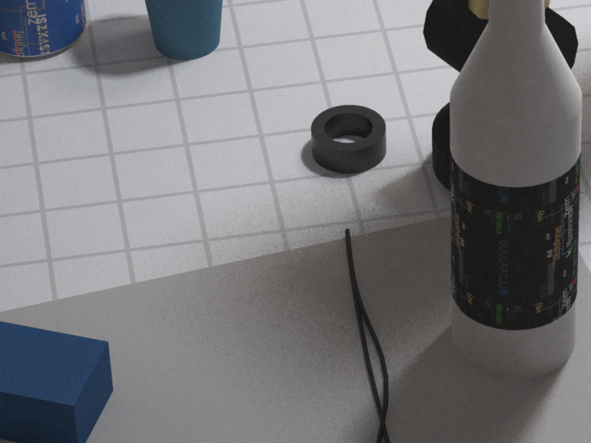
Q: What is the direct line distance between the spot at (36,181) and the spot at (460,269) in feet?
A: The distance is about 1.1 feet.
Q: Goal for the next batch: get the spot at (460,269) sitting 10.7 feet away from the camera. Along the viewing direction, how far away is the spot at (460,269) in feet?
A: Estimated at 6 feet.
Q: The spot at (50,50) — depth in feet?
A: The spot at (50,50) sits about 7 feet away.
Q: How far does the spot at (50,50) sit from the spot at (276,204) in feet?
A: Straight line: 0.7 feet.
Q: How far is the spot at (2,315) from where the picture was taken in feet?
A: Around 6.3 feet.
